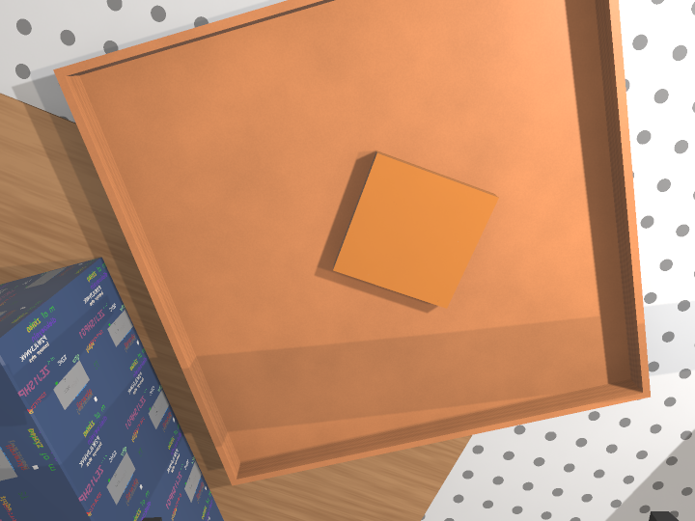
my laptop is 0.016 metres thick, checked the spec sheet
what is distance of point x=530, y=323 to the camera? About 0.295 metres.
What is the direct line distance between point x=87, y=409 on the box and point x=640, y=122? About 0.293 metres.
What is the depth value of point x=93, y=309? About 0.265 metres.
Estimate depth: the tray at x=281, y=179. About 0.267 metres.
